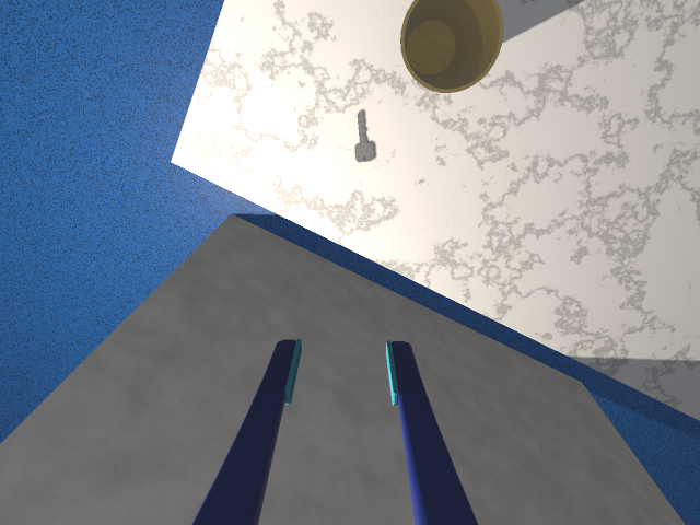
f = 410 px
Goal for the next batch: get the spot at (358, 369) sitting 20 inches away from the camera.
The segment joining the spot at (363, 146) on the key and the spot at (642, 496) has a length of 39.4 inches.
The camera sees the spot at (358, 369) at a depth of 31.4 inches.
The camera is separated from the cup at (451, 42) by 16 inches.
